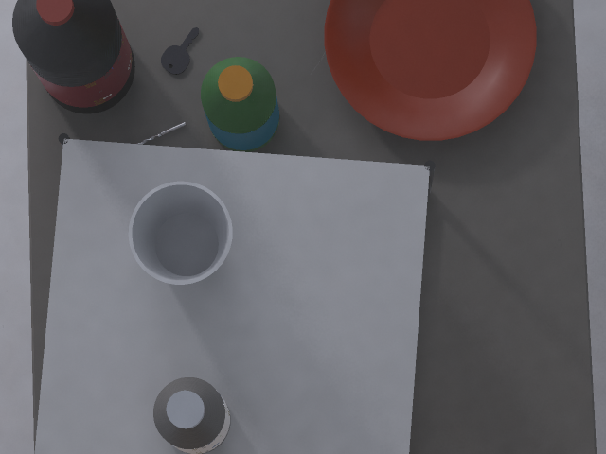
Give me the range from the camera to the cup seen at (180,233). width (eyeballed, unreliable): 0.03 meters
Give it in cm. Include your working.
Real span ≈ 8.8 cm
Edge pixels: (129, 233), (232, 233)
Span in pixels = 232 - 129 = 103 px
Focal length ≈ 2990 px
Depth = focal length * real span / span in pixels = 2990 * 8.8 / 103 = 255.5 cm
